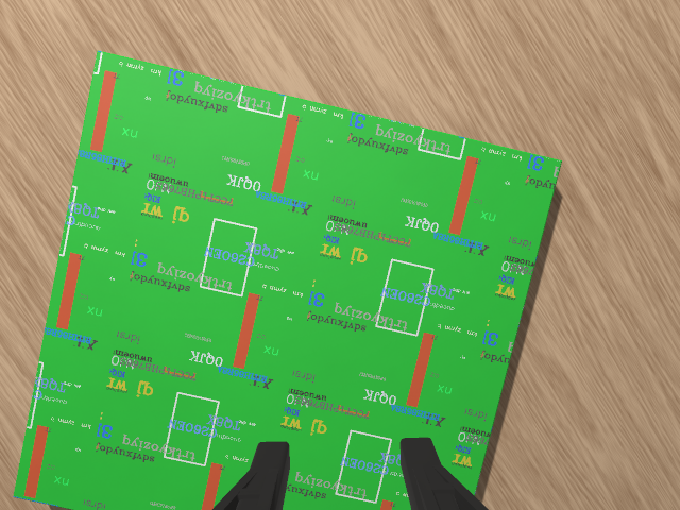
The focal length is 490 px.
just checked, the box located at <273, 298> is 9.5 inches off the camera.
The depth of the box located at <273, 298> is 9.5 inches.
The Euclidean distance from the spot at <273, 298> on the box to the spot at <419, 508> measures 5.9 inches.
